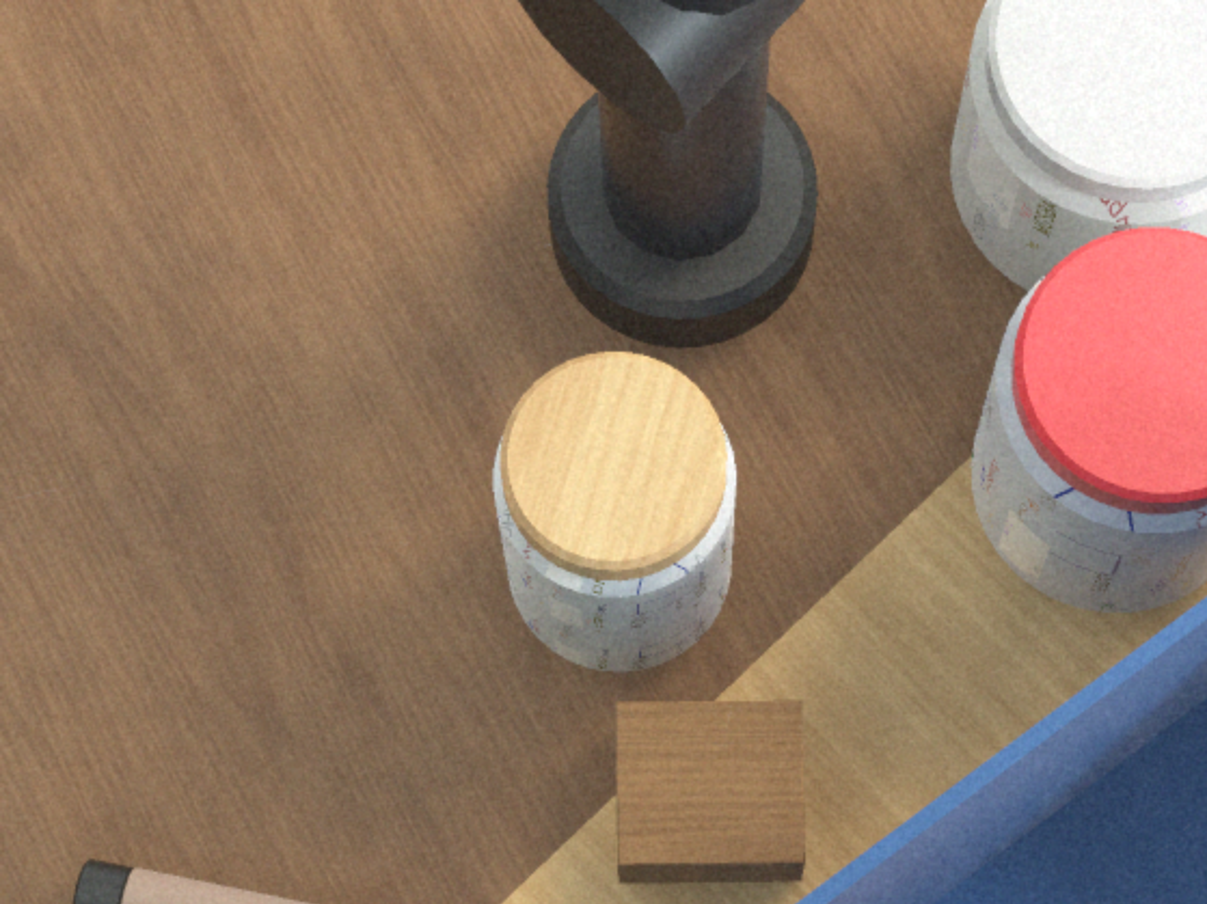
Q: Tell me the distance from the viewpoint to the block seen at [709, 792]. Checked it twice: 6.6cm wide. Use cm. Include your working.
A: Actual span ≈ 6.6 cm, as given
Endpoints: (619, 793), (802, 790)
Apparent span = √((802 - 619)² + (793 - 790)²) = 183 px
Focal length ≈ 3770 px
Depth = focal length · actual span / apparent span = 3770 · 6.6 / 183 = 136.0 cm
